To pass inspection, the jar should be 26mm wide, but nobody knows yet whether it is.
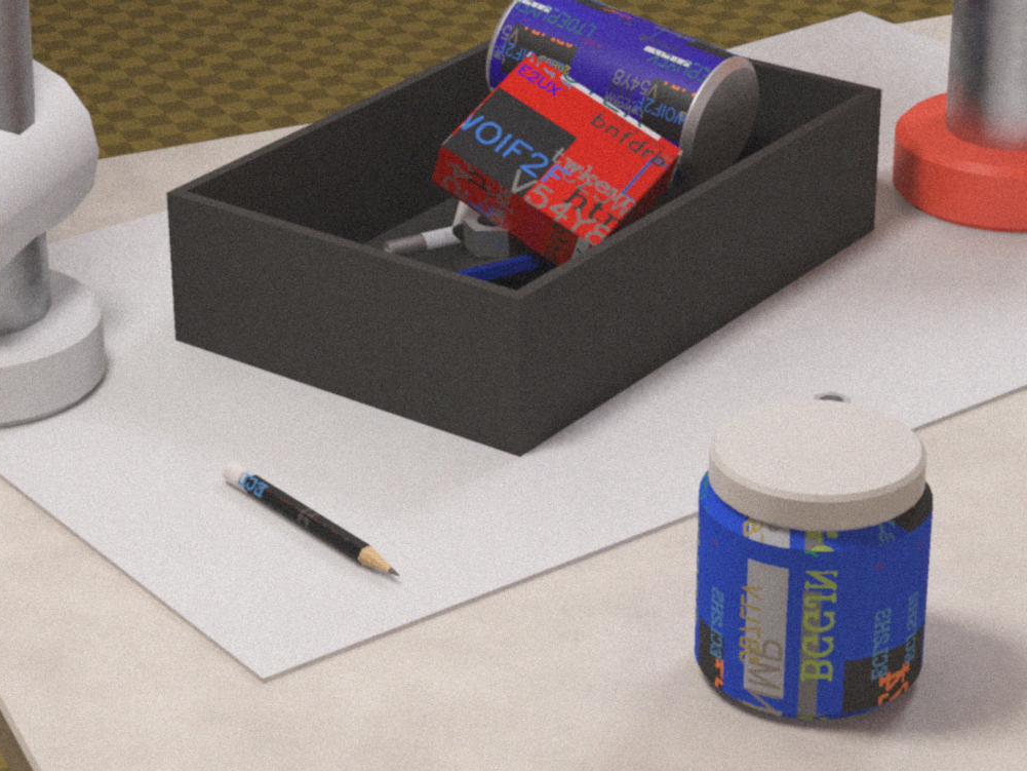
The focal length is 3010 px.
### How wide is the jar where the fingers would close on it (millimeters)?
about 85mm

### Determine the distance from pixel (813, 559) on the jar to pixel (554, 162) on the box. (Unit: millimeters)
about 341mm

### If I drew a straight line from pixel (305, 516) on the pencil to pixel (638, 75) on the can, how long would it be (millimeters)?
about 321mm

